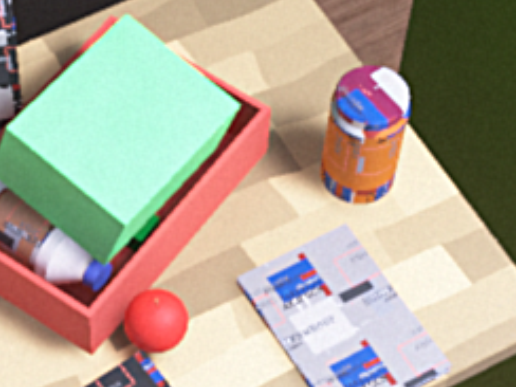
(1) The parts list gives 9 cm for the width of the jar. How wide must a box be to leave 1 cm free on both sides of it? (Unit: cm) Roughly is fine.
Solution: 11 cm.
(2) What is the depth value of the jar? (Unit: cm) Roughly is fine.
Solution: About 216 cm.
